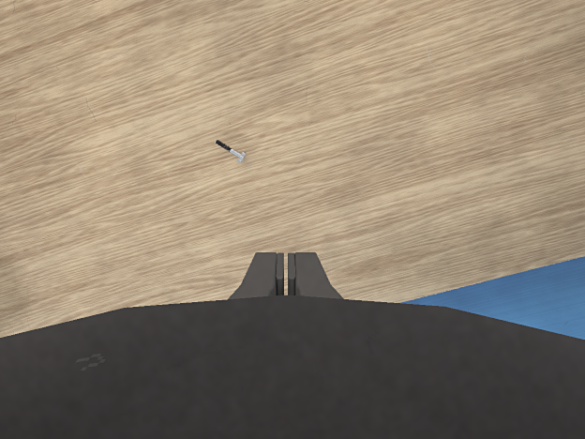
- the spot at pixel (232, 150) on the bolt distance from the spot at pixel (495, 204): 30 centimeters
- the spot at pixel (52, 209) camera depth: 37.7 centimeters
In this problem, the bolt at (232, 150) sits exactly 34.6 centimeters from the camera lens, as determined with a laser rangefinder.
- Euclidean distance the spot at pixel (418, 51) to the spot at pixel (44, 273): 49.1 centimeters
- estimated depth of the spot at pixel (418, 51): 32.2 centimeters
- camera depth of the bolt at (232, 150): 34.6 centimeters
